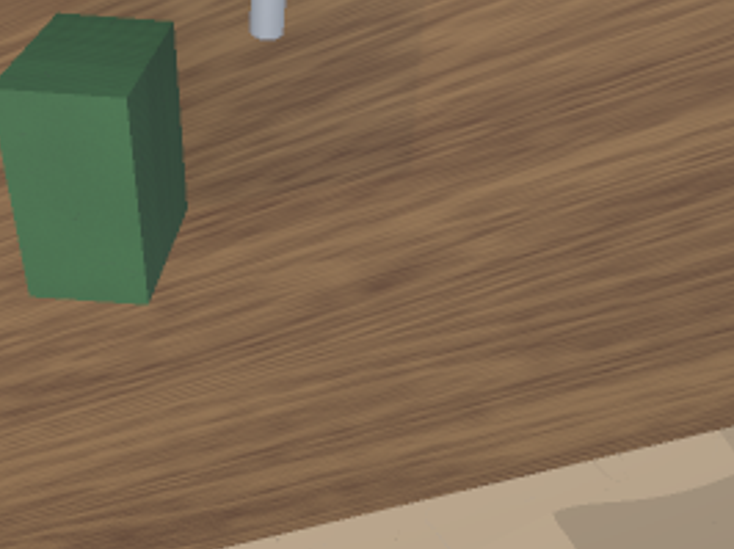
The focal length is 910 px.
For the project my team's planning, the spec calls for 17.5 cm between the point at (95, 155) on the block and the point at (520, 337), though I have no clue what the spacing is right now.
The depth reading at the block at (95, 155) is 15.5 cm.
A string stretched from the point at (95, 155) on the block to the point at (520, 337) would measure 10.9 cm.
